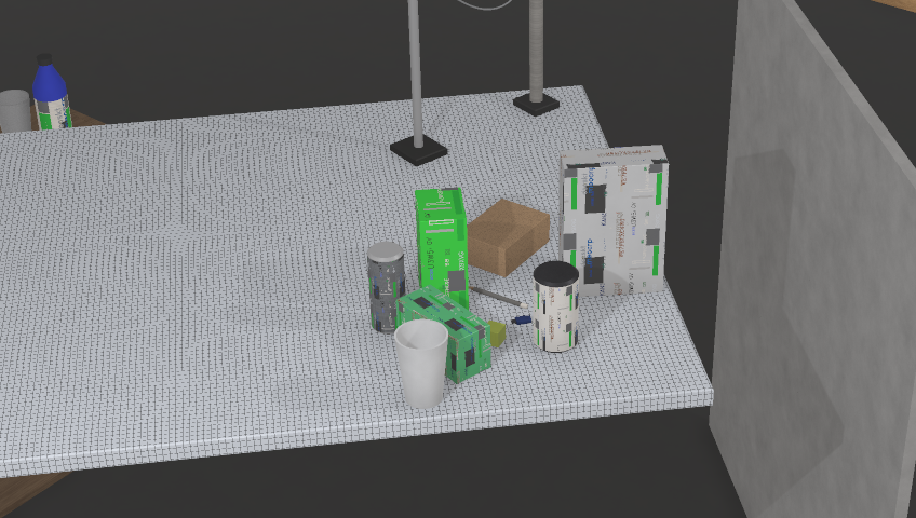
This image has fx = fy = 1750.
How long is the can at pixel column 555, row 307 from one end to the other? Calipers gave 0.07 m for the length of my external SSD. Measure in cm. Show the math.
Distance ≈ 250.9 cm
Edge pixels: (555, 261), (555, 352)
Size in pixels = 352 - 261 = 91 px
Actual size = distance × size in pixels / focal length = 250.9 × 91 / 1750 = 13.0 cm
